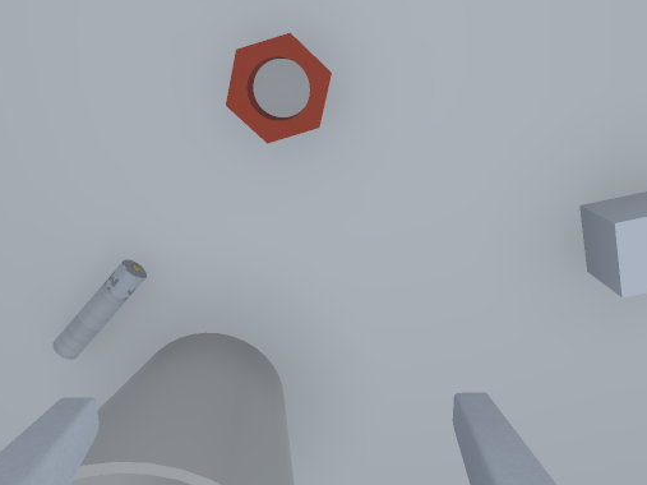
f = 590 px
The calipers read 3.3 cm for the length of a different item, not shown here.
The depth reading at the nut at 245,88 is 19.5 cm.
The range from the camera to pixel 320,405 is 24.6 cm.
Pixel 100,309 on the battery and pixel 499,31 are 17.7 cm apart.
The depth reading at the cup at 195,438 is 15.5 cm.
